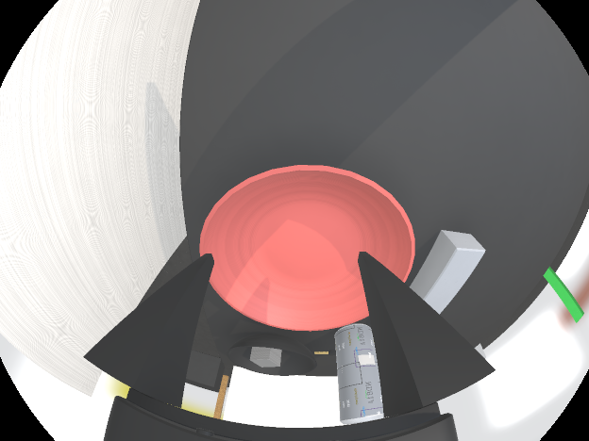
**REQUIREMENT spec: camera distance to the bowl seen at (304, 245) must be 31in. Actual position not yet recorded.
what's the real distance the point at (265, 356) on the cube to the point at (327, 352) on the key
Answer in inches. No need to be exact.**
~4in

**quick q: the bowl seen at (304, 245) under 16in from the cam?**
yes

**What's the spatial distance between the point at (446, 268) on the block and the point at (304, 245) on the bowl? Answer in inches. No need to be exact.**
~5in

